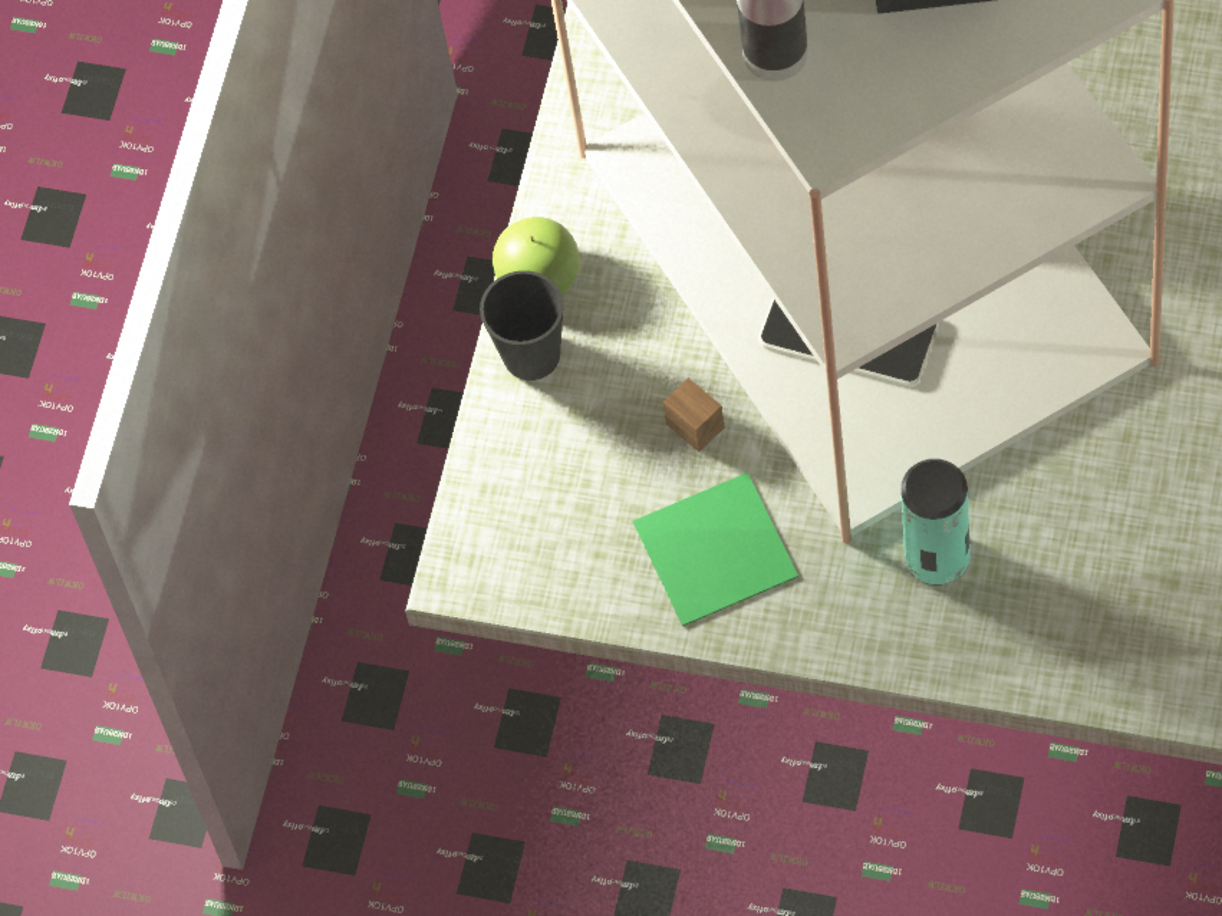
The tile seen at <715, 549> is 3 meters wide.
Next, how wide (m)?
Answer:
Roughly 0.1 meters. The 3 meters figure must have the wrong number or unit.
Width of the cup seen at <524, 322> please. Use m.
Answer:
About 0.07 meters.
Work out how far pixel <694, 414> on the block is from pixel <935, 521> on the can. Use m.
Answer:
Approximately 0.26 meters.
